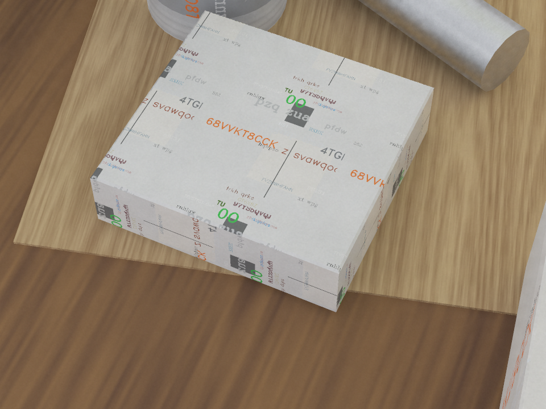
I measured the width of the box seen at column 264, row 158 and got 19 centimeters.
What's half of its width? That comes to 9.5 centimeters.
